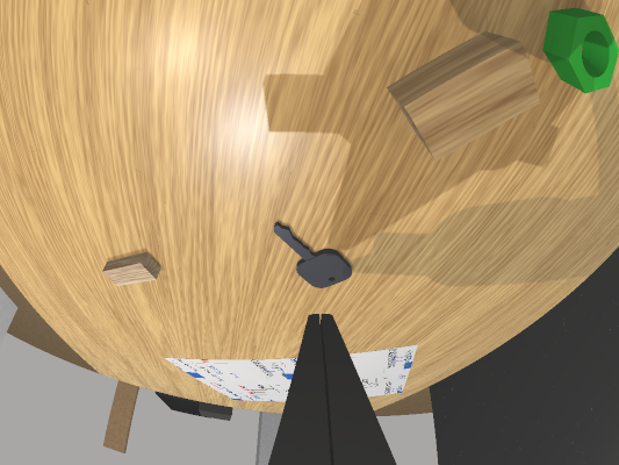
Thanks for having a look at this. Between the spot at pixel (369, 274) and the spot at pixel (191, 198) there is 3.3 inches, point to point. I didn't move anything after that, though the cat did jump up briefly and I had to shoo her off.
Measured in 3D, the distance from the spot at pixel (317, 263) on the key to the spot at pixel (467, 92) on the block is 3.4 inches.
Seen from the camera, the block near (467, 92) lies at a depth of 2.1 inches.
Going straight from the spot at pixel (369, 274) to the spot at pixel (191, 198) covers 3.3 inches.
